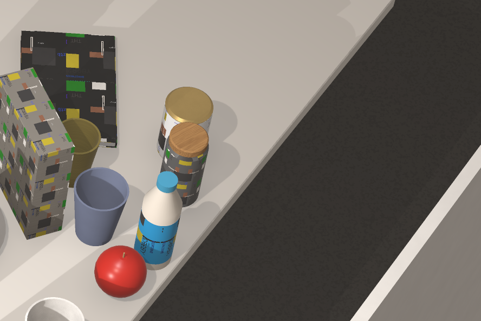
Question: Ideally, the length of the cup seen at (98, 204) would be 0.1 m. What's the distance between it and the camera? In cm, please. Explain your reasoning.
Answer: Physical span ≈ 11.7 cm
Edge pixels: (100, 167), (103, 244)
Span in the image = √((103 - 100)² + (244 - 167)²) = 77 px
Focal length ≈ 2750 px
Distance = focal length · physical span / span in the image = 2750 · 11.7 / 77 = 417.9 cm
